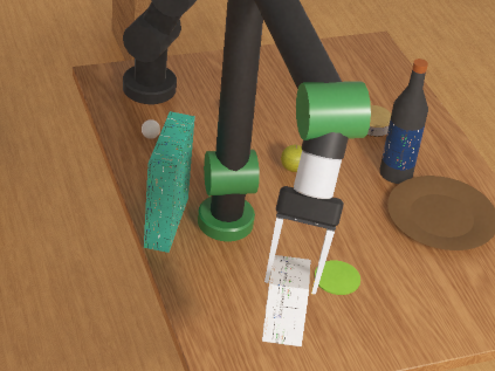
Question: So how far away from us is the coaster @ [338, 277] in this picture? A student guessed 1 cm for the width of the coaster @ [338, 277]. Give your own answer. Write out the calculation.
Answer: True size ≈ 7.7 cm
Opposite edges: (321, 273), (358, 284)
Size in pixels = √((358 − 321)² + (284 − 273)²) = 39 px
Focal length ≈ 1160 px
Depth = focal length × true size / size in pixels = 1160 × 7.7 / 39 = 229.0 cm
